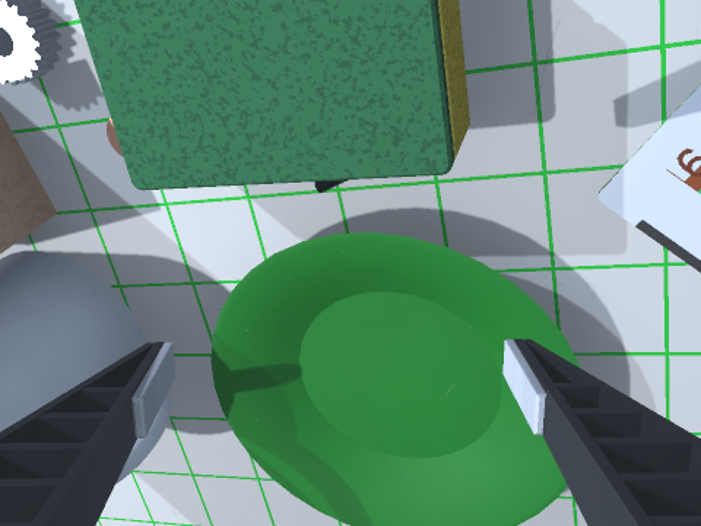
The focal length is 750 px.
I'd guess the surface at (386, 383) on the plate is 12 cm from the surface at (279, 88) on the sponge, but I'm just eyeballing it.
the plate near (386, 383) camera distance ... 30.1 cm
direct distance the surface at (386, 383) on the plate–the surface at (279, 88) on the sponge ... 13.6 cm
